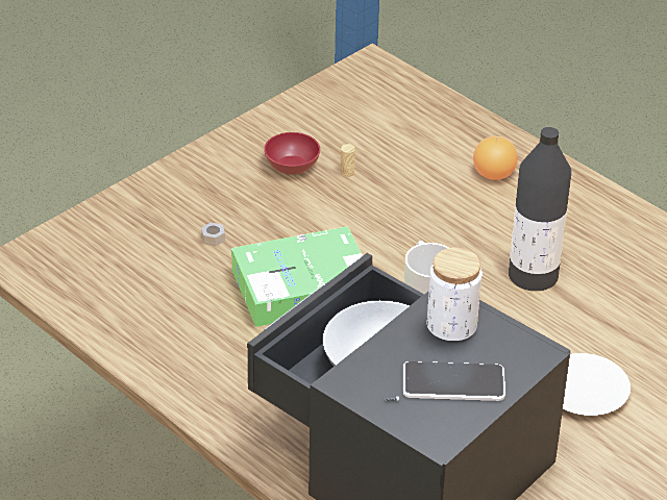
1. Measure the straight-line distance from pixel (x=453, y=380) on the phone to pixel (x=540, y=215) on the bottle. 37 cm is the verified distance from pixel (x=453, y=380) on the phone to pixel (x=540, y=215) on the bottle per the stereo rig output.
37 cm
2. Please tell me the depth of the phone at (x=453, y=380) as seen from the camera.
Approximately 198 cm
